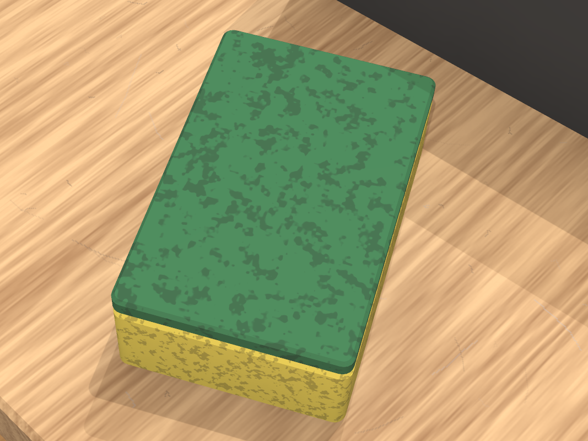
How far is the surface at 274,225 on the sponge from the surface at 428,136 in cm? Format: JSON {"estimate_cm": 8.5}
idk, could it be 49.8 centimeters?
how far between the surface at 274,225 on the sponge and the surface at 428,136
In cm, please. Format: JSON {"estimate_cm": 8.5}
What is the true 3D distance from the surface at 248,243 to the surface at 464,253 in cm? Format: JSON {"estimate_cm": 7.7}
